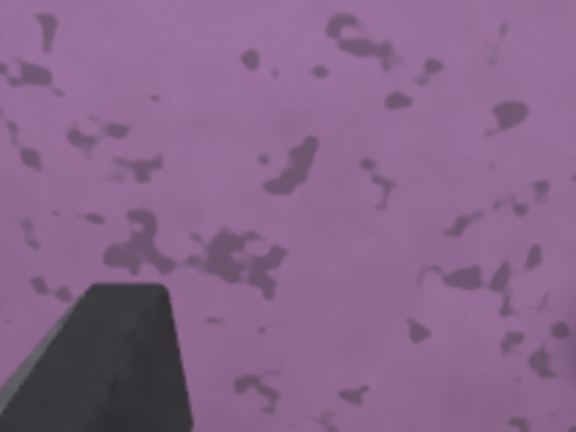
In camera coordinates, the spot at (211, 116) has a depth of 143 millimetres.
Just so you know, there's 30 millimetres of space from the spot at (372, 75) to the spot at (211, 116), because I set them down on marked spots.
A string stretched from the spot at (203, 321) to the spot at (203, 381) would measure 16 millimetres.
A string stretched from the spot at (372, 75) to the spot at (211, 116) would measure 30 millimetres.
